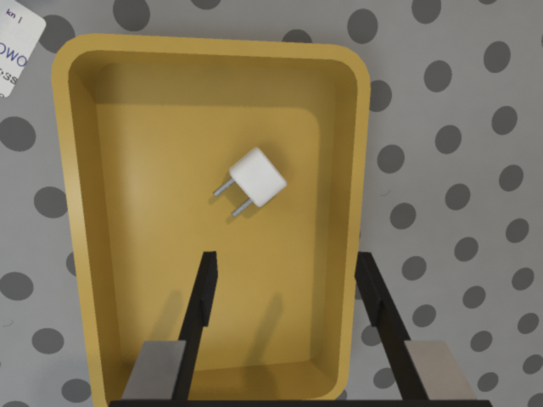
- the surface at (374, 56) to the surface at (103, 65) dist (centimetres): 18
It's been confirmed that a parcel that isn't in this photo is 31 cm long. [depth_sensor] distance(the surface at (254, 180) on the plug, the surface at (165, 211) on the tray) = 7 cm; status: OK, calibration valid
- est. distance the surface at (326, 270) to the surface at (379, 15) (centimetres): 19
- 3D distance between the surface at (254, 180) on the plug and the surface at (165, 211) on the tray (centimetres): 7
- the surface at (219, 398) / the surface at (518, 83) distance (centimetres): 33
